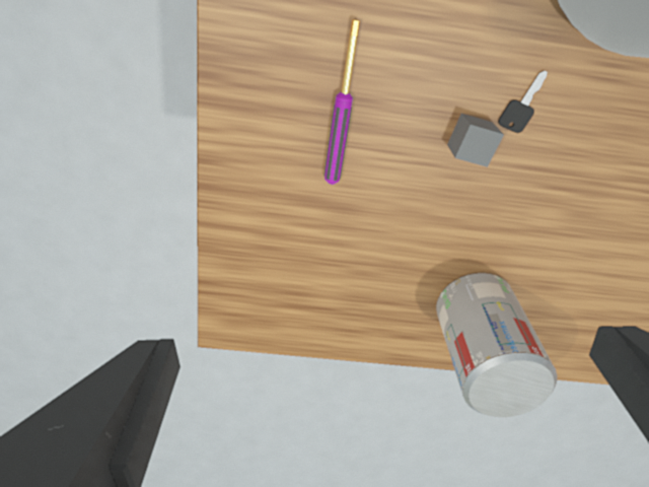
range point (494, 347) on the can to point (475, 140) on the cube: 159 mm
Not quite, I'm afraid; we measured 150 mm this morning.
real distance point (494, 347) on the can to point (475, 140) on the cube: 150 mm
